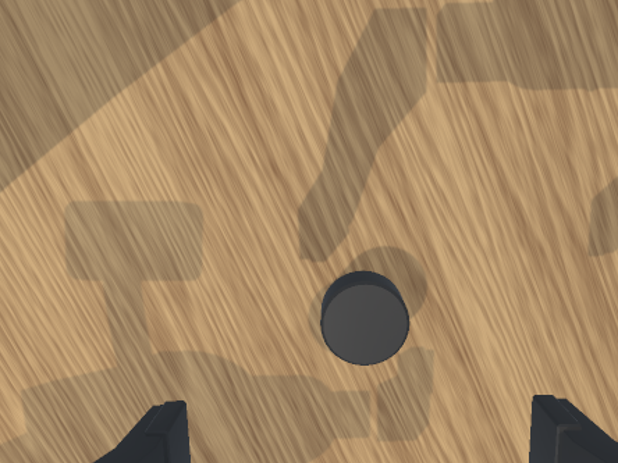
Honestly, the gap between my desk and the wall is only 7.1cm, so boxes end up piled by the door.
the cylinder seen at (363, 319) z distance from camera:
22.4cm.
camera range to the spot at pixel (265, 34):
22.8cm.
